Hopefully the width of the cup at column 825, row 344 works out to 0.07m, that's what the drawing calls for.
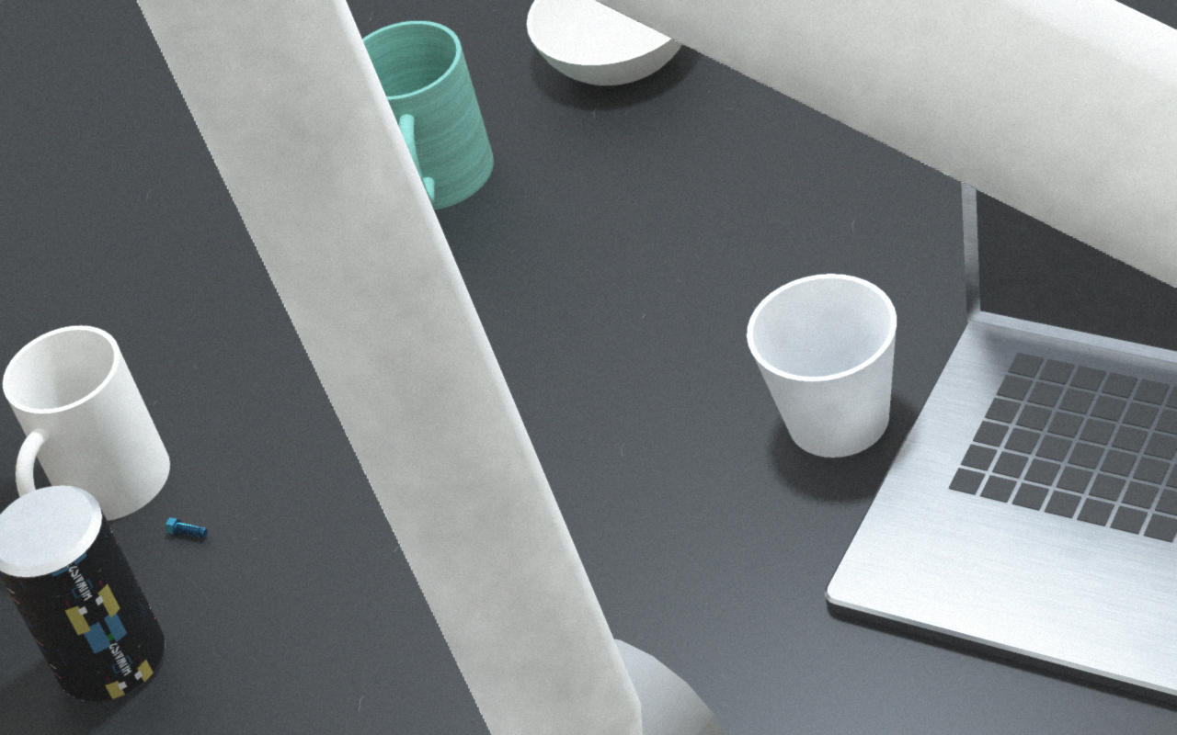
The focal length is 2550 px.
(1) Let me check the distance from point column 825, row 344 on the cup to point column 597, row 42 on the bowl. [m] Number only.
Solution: 0.39
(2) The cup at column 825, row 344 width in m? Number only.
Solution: 0.08
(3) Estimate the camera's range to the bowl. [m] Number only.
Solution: 1.81
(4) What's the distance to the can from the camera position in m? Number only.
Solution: 1.4
